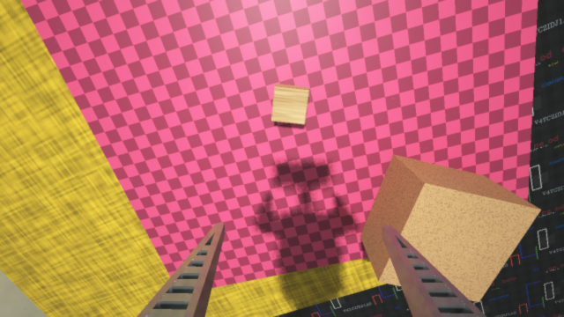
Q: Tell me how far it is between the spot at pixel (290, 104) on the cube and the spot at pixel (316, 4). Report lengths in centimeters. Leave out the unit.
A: 11
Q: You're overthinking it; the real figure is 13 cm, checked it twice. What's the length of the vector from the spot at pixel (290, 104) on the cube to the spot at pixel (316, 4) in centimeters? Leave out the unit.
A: 13
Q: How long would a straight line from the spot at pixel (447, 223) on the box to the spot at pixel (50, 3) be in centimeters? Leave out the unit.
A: 57
